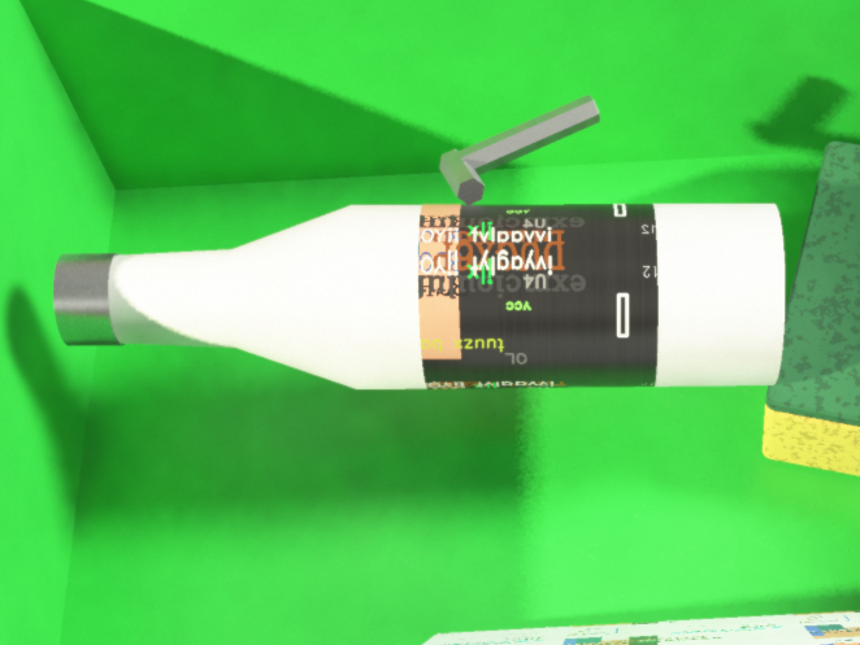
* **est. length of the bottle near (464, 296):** 9 in.
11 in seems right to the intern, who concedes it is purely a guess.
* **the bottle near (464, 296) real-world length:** 9 in.
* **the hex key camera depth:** 21 in.
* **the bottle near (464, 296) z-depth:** 20 in.
